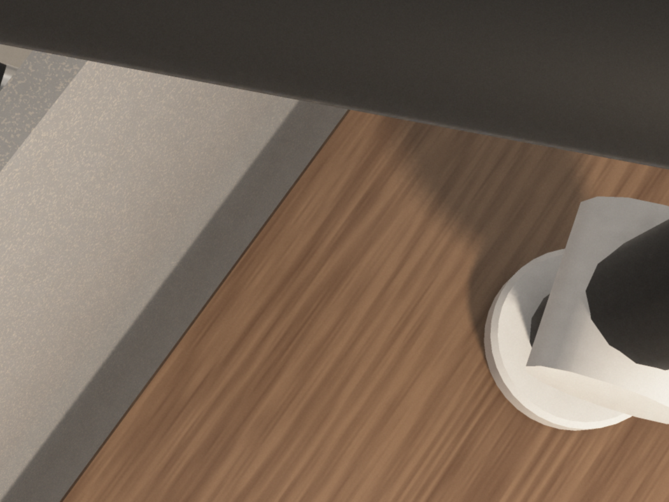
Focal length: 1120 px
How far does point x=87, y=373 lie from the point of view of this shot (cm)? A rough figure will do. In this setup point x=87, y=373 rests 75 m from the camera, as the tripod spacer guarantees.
75 m can't be right. It looks like about 75 cm.

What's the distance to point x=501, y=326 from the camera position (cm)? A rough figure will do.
71 cm

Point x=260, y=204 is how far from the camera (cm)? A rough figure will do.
93 cm

